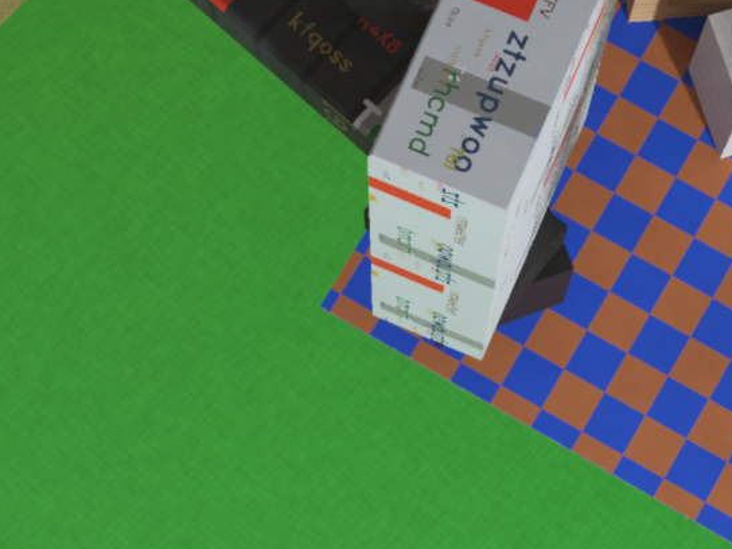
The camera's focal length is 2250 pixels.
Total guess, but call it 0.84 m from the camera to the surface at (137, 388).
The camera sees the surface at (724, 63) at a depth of 0.791 m.
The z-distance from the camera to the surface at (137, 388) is 1.565 m.
